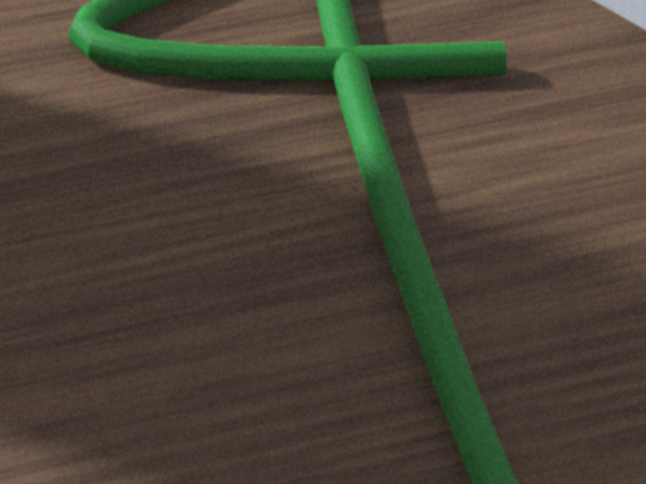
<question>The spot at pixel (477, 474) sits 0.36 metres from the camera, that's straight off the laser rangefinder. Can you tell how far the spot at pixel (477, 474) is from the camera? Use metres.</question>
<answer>0.36 metres</answer>
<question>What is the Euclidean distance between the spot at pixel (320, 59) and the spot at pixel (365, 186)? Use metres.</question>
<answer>0.03 metres</answer>
